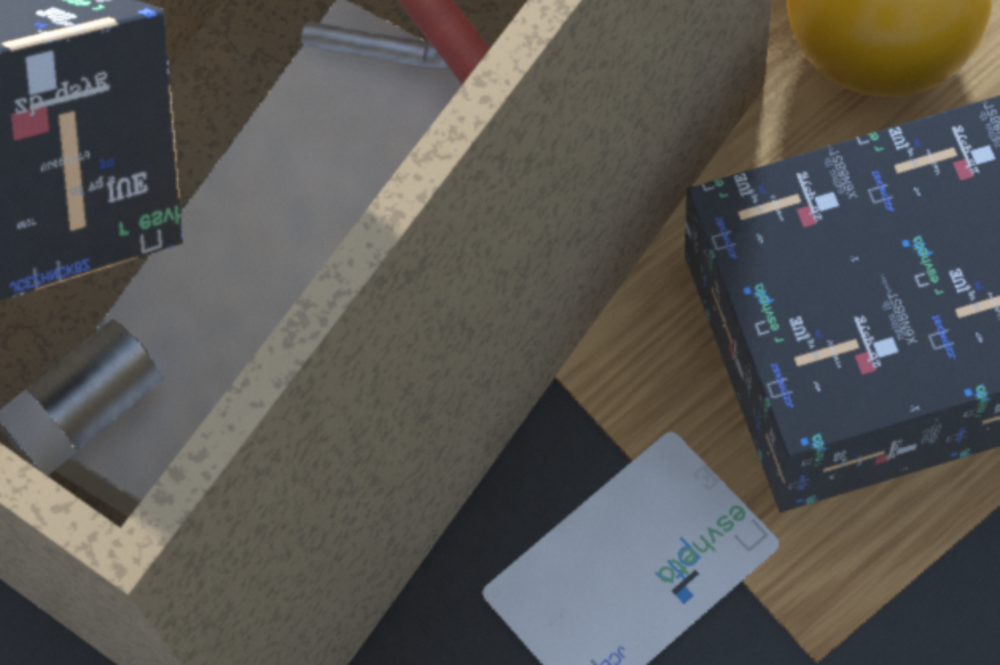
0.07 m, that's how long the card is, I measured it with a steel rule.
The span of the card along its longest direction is 0.07 m.
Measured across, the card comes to 0.04 m.
